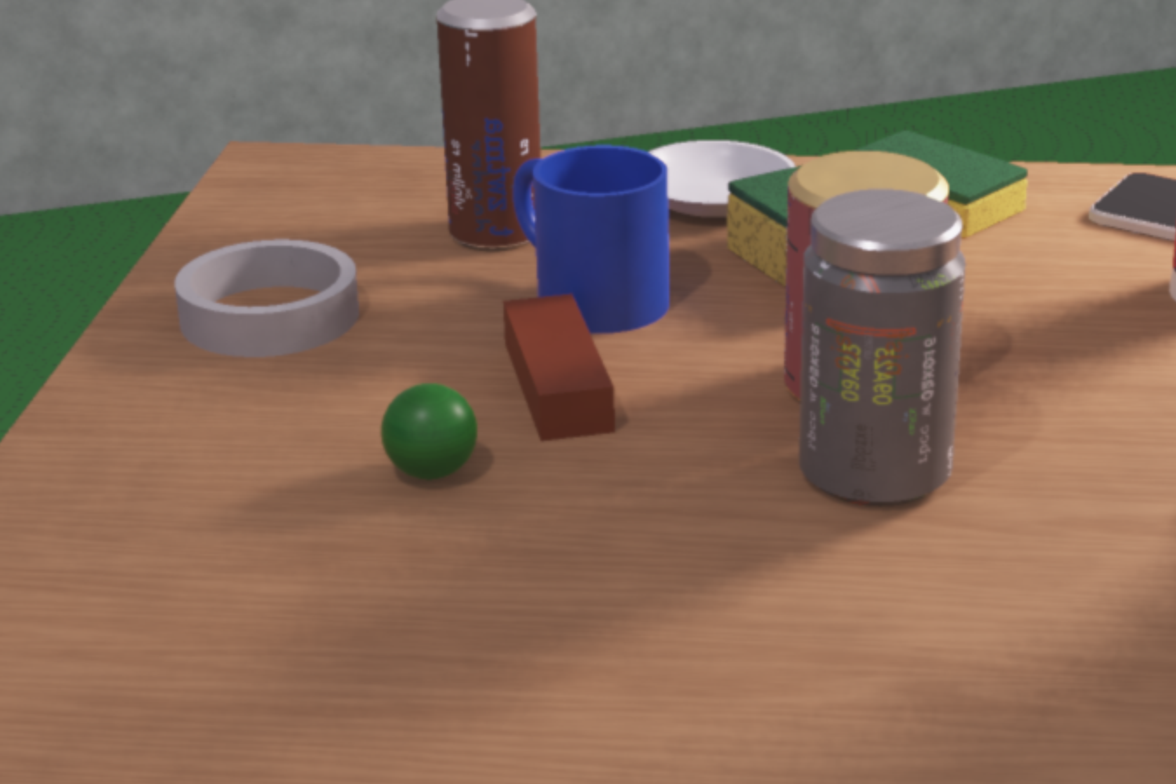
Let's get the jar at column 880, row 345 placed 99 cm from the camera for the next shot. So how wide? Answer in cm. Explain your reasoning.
Distance from the camera ≈ 87.7 cm
Endpoints: (801, 345), (958, 349)
Apparent size = sqrt((958 - 801)^2 + (349 - 345)^2) = 157 px
Focal length ≈ 2060 px
Actual size = distance from the camera * apparent size / focal length = 87.7 * 157 / 2060 = 6.7 cm
